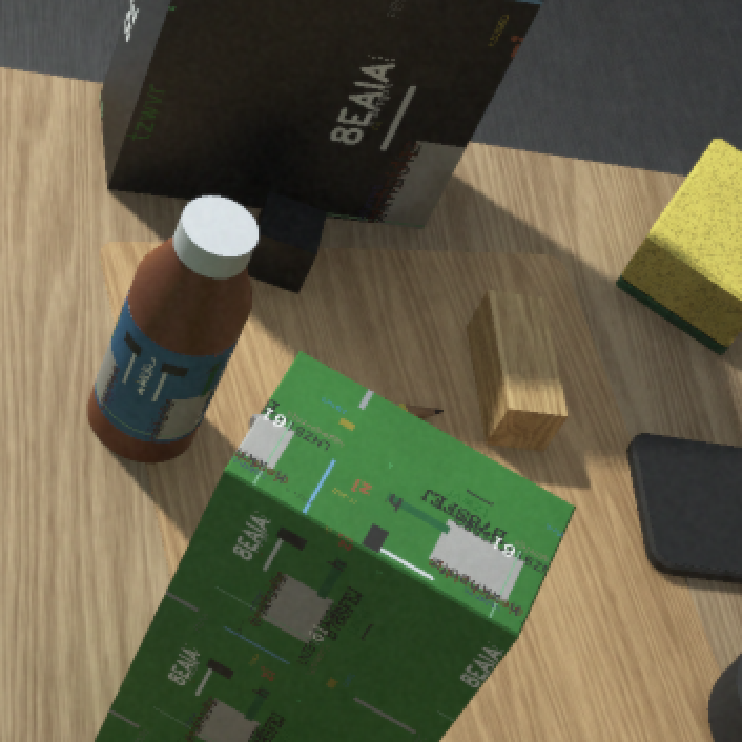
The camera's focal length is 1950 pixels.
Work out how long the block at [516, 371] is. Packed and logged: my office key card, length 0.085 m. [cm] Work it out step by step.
Depth ≈ 89.6 cm
Edges: (503, 292), (529, 448)
Size in the image = √((529 - 503)² + (448 - 292)²) = 158 px
Real size = depth × size in the image / focal length = 89.6 × 158 / 1950 = 7.3 cm
